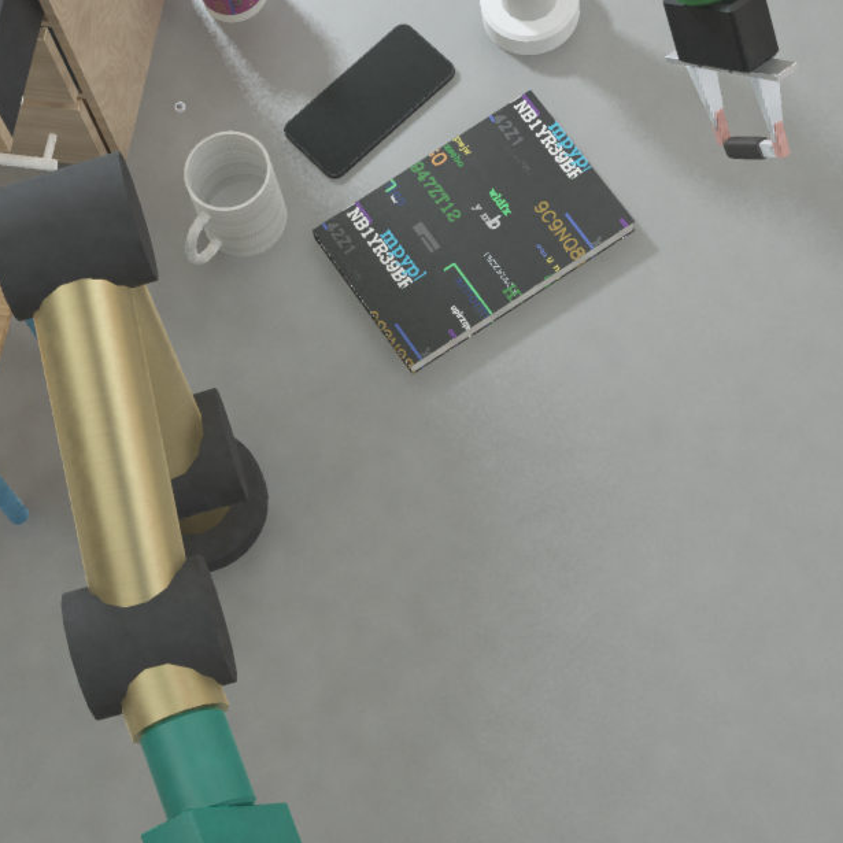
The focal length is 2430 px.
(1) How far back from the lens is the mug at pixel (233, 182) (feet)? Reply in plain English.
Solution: Around 7.5 ft.
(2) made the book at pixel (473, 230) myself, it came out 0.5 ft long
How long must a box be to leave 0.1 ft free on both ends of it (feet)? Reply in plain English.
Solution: That comes to 0.7 ft.
